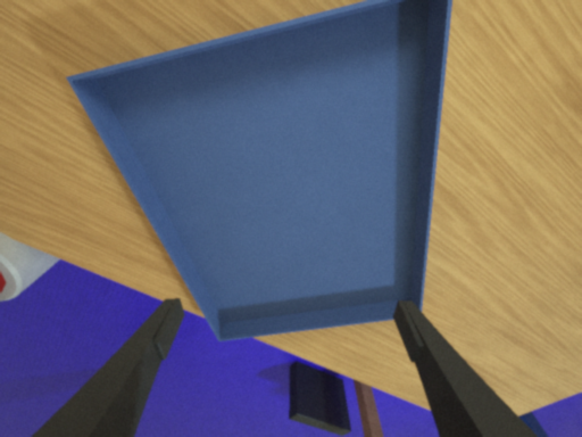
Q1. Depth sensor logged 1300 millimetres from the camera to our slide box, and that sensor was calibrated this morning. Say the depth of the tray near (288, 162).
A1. 204 millimetres

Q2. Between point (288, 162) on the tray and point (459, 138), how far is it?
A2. 134 millimetres

